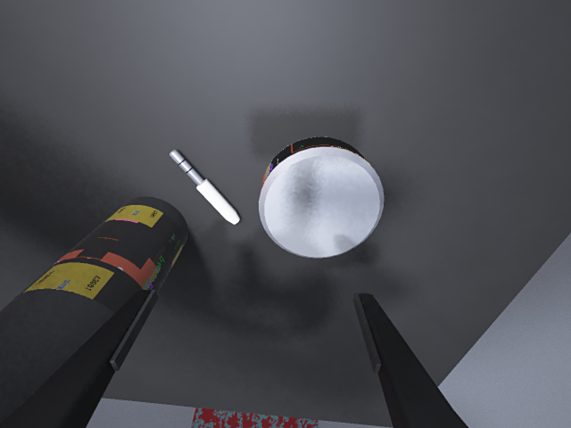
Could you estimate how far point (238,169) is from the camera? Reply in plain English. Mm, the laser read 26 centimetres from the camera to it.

26 centimetres, as you mentioned.

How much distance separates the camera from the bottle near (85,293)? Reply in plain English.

The camera is 16.4 centimetres from the bottle near (85,293).

